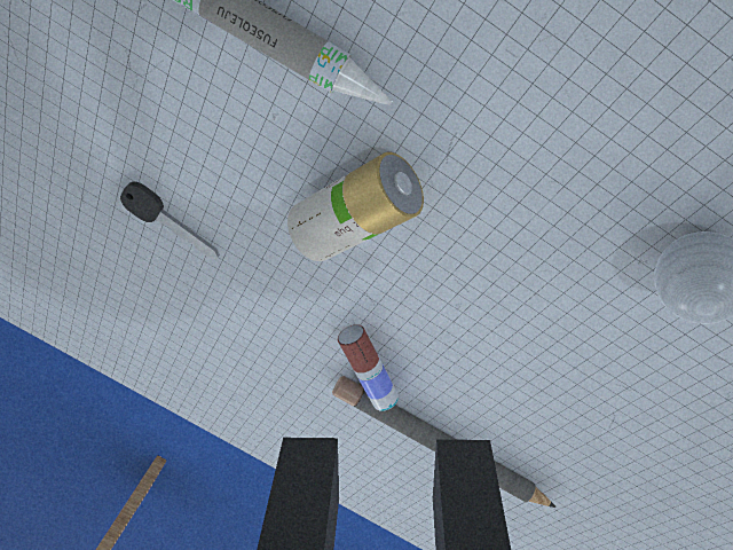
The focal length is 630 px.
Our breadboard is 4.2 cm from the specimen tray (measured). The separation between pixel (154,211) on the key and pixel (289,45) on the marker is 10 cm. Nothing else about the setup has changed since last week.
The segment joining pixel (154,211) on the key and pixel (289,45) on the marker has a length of 10 cm.
